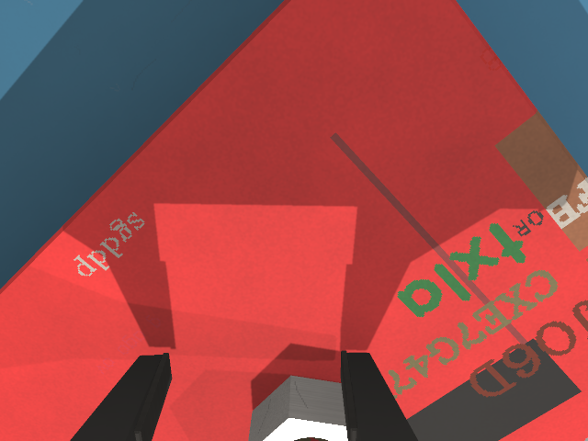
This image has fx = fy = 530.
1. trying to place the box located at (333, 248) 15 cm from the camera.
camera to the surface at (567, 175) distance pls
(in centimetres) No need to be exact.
About 10 cm
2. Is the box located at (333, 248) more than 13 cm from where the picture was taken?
No
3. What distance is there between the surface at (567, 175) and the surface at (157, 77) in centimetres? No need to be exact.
About 14 cm
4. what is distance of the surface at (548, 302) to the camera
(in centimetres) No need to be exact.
About 11 cm
